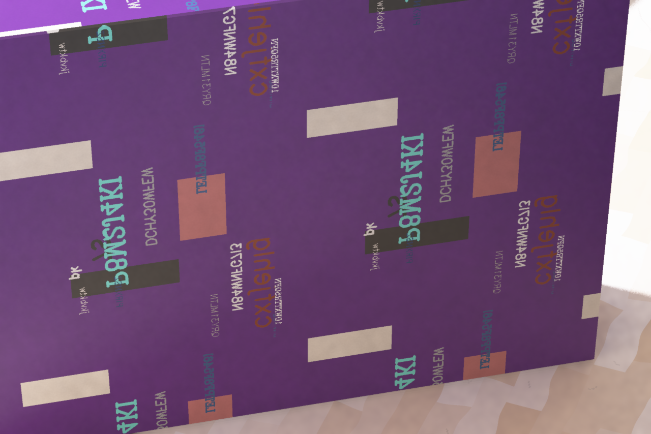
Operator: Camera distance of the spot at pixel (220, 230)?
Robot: approx. 98.6 cm
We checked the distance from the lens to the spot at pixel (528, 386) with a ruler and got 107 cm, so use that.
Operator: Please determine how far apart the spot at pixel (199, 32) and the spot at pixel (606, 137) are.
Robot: approx. 18.4 cm
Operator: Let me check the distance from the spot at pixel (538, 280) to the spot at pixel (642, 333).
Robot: approx. 7.8 cm
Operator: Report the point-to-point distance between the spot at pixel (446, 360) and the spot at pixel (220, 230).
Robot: approx. 13.4 cm
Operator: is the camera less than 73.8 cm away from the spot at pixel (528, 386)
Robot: no
